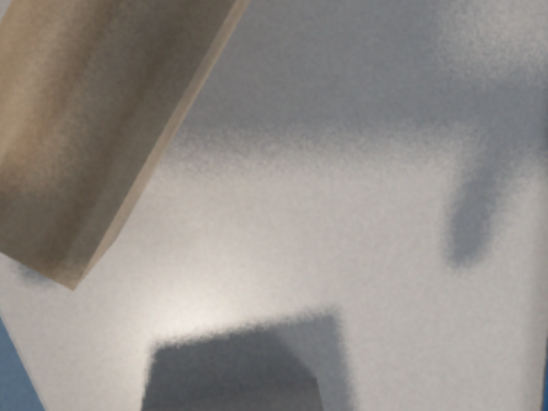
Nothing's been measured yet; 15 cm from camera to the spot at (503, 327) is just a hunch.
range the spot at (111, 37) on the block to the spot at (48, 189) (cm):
3
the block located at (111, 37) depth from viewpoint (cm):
13
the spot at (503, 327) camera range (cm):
19
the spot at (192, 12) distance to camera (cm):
13
